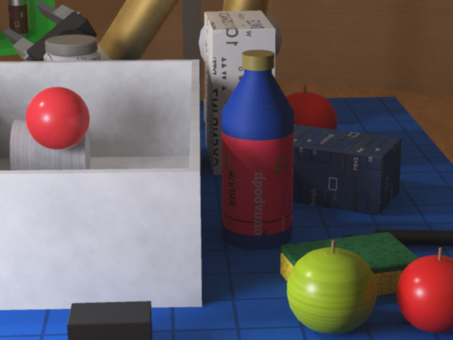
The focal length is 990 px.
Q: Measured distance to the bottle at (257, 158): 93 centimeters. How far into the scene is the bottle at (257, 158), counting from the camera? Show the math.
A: Distance = 93.0 cm, as given
Answer: 93.0 cm
